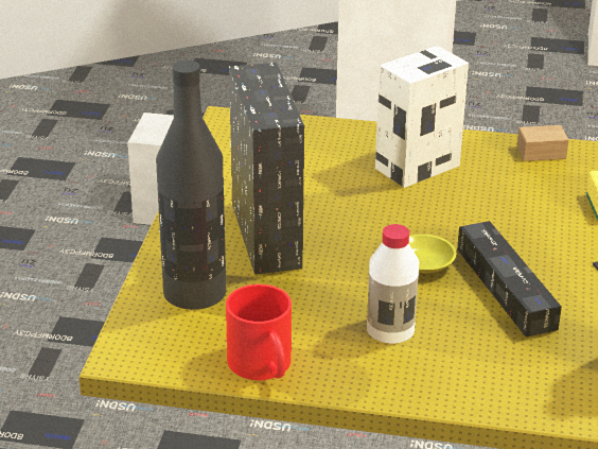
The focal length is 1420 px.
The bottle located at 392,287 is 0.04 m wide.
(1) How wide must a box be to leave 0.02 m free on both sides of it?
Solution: 0.08 m
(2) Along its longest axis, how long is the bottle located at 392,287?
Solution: 0.11 m
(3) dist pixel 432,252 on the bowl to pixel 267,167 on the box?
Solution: 0.19 m
